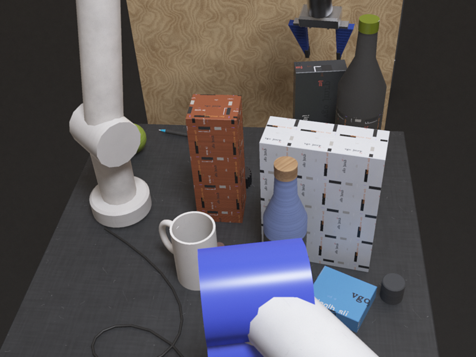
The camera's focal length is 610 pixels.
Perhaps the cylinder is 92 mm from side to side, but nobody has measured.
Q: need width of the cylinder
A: About 32 mm.
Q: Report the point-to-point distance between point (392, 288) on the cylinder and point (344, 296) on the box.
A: About 67 mm.
